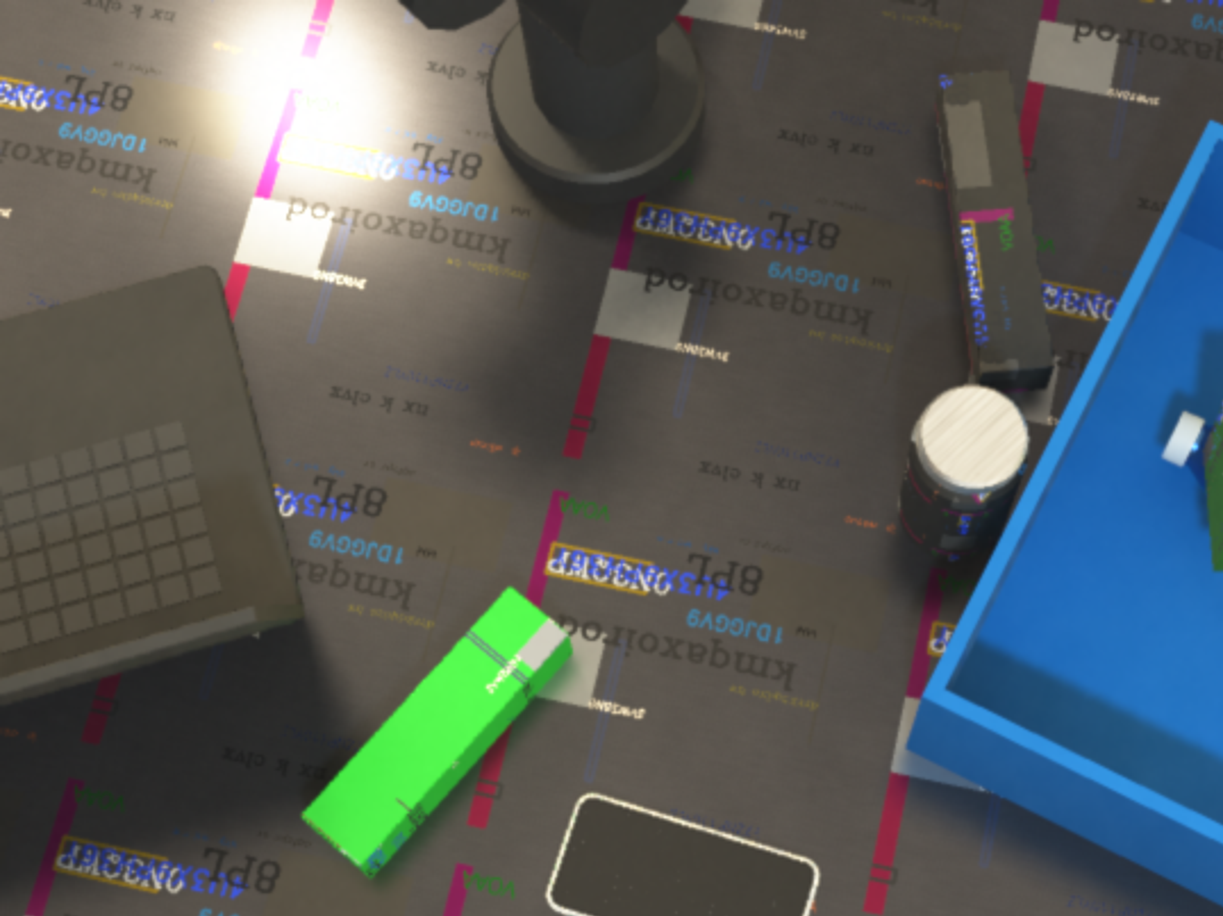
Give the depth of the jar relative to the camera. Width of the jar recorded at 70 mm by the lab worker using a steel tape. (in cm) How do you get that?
Actual size ≈ 7.0 cm (as stated)
Opposite edges: (908, 461), (1017, 484)
Apparent size = √((1017 − 908)² + (484 − 461)²) = 111 px
Focal length ≈ 2180 px
Depth = focal length × actual size / apparent size = 2180 × 7.0 / 111 = 137.5 cm
